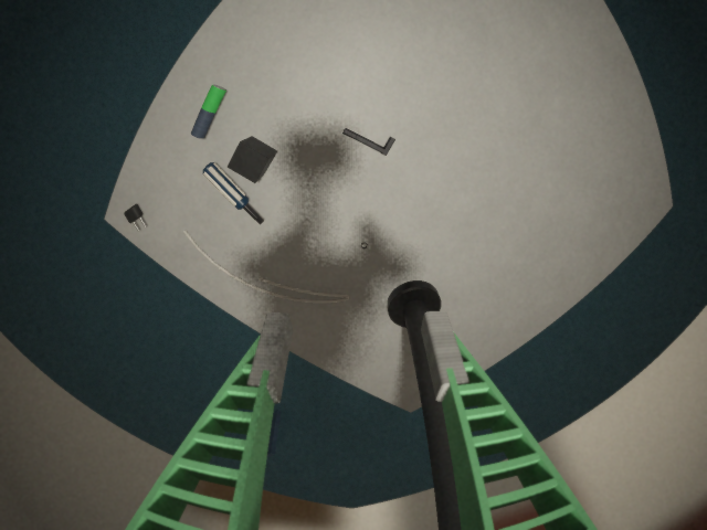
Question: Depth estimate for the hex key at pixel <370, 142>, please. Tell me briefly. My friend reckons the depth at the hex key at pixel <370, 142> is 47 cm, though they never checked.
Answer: About 34.4 cm from the camera.

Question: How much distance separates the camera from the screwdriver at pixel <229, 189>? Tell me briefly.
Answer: About 35.5 cm from the camera.

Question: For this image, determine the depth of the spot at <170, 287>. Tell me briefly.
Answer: 146.1 cm.

